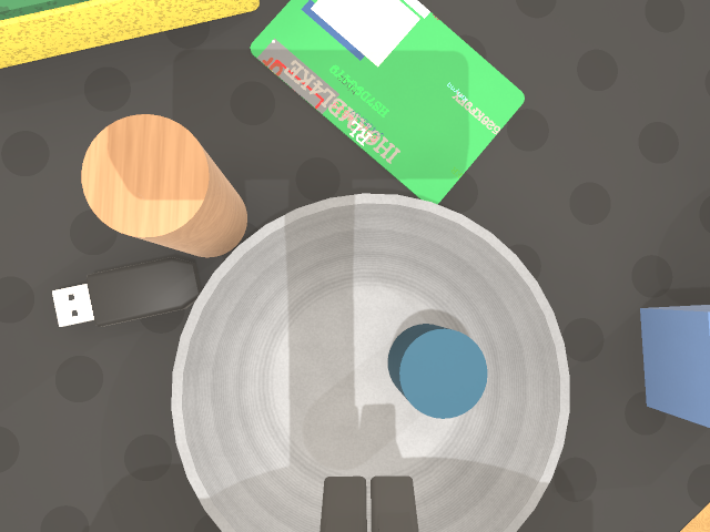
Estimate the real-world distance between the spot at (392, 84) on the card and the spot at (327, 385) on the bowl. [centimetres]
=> I get 10.7 cm.
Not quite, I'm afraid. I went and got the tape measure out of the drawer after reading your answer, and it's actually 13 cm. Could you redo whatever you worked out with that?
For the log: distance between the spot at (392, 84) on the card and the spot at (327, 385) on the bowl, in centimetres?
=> It's 13 cm, as stated.
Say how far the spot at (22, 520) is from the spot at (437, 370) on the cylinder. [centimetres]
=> I get 17.5 cm.
